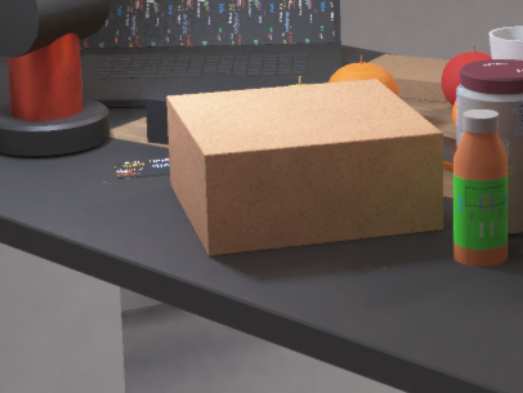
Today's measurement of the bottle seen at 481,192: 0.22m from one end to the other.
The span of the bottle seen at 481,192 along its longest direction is 0.22m.
